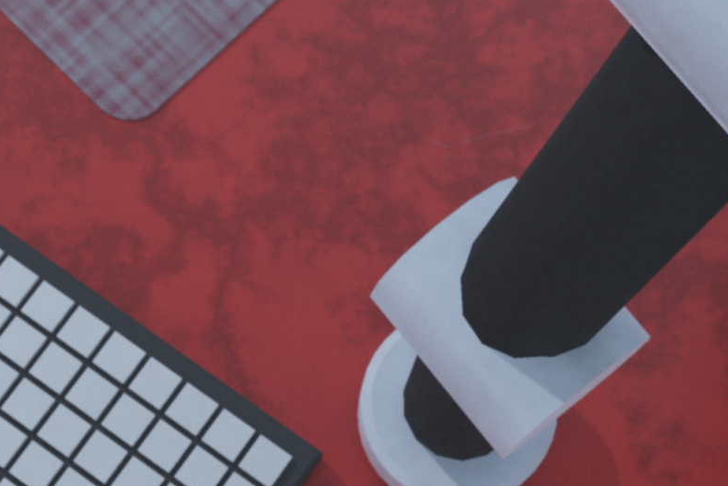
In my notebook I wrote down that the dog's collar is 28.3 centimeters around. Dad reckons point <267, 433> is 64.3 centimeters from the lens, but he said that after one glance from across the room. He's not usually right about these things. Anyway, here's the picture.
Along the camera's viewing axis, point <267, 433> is 74.1 centimeters out.
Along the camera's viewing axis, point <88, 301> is 75.2 centimeters out.
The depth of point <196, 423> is 73.8 centimeters.
